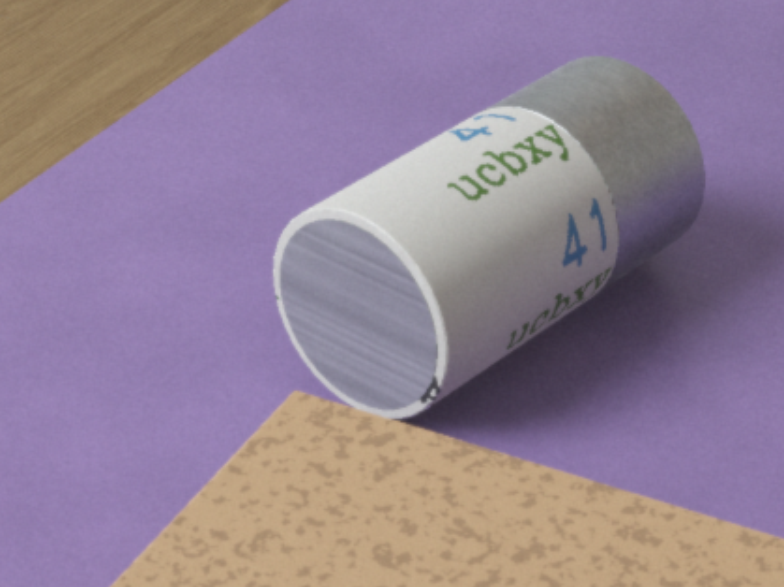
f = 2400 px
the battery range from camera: 10 inches
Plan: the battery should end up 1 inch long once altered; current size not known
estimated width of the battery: 1 inch
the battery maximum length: 2 inches
